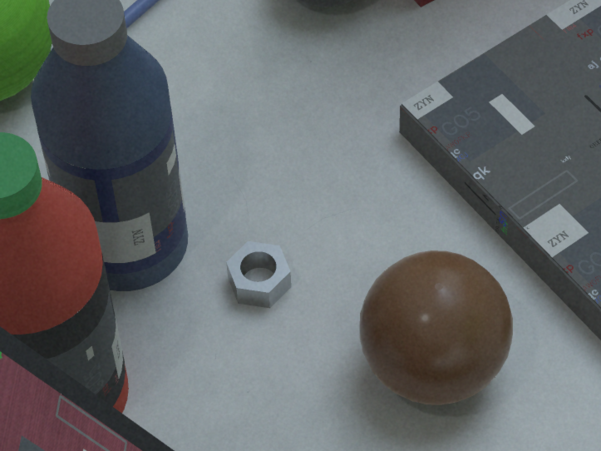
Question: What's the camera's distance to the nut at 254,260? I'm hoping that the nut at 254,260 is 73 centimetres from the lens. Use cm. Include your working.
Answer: Real size ≈ 2.8 cm
Edges: (231, 285), (287, 263)
Size in the image = √((287 - 231)² + (285 - 263)²) = 60 px
Focal length ≈ 1900 px
Depth = focal length × real size / size in the image = 1900 × 2.8 / 60 = 88.7 cm
